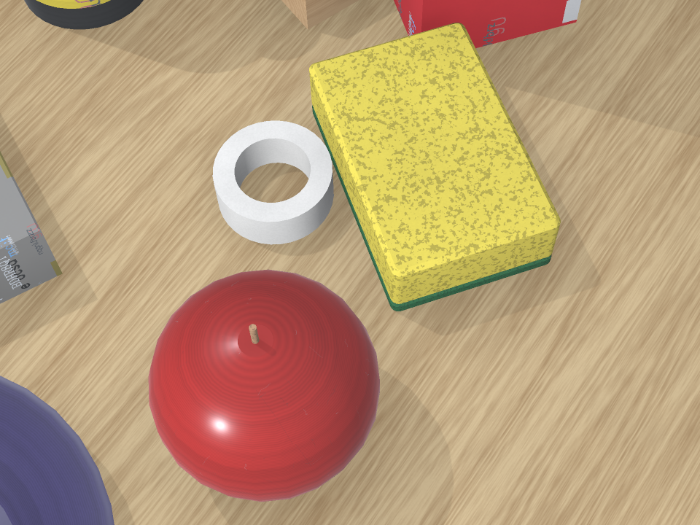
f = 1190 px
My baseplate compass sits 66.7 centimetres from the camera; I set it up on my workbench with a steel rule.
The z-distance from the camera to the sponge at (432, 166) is 48.1 centimetres.
